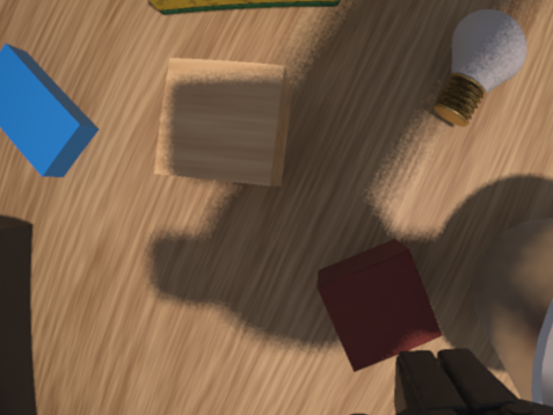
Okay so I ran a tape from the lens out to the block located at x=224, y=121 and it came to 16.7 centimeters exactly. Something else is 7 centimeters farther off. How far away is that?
23.7 centimeters.
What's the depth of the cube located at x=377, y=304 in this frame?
~17.1 centimeters.
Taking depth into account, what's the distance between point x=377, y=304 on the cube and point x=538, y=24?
~15.6 centimeters.
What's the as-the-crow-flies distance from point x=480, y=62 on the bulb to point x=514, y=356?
~11.5 centimeters.
